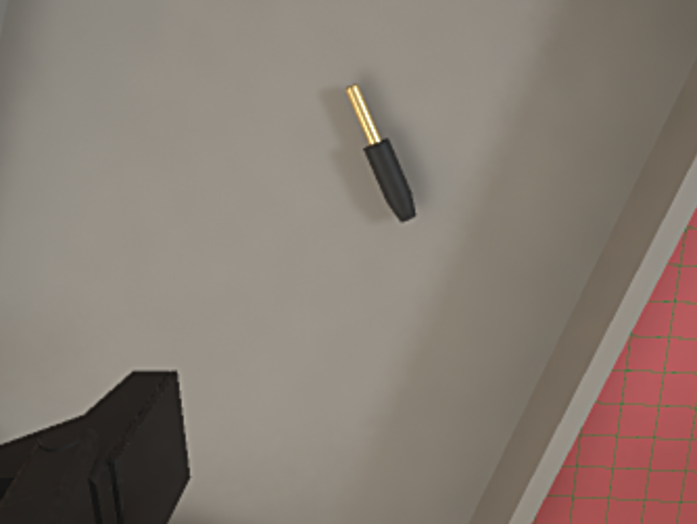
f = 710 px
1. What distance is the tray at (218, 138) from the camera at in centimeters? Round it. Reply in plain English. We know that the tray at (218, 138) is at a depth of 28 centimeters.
No need to estimate: it's 28 centimeters.
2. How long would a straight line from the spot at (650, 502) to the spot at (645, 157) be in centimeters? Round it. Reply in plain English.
It comes to 16 centimeters.
